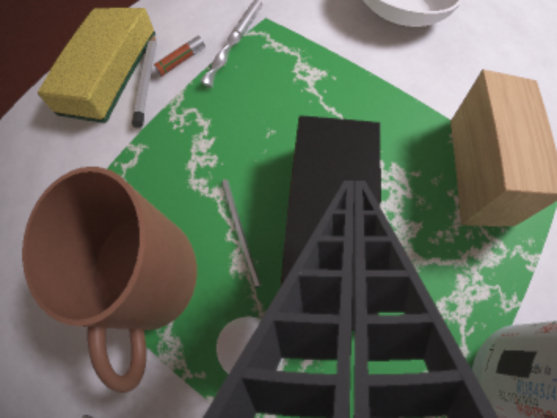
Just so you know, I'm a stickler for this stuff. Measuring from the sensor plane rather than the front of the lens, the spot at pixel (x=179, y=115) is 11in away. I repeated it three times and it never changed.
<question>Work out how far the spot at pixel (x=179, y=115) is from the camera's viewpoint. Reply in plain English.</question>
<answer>You said it's 11in.</answer>
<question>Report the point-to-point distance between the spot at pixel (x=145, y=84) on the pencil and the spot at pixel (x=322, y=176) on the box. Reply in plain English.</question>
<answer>7.4in</answer>
